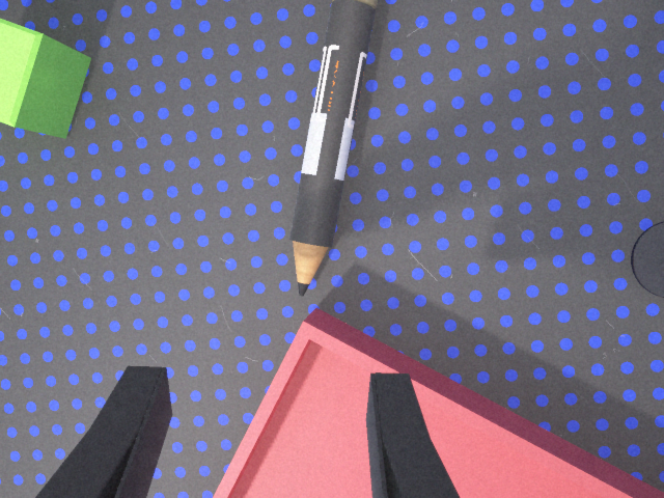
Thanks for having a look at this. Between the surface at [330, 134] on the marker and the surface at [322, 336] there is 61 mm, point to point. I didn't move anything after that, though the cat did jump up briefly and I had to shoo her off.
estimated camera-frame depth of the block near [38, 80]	175 mm
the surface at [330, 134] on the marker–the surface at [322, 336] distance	61 mm
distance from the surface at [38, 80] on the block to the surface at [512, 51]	147 mm
